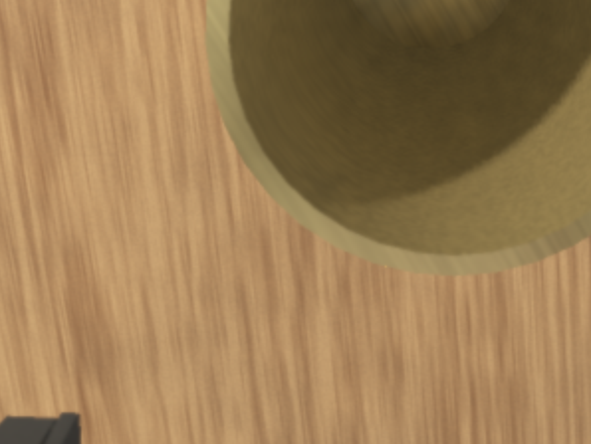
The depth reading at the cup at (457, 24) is 25 cm.
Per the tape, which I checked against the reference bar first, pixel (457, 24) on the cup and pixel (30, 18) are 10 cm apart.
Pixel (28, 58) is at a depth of 26 cm.
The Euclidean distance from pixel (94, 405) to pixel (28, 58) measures 9 cm.
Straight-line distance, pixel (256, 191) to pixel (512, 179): 11 cm.
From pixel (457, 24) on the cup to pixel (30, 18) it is 10 cm.
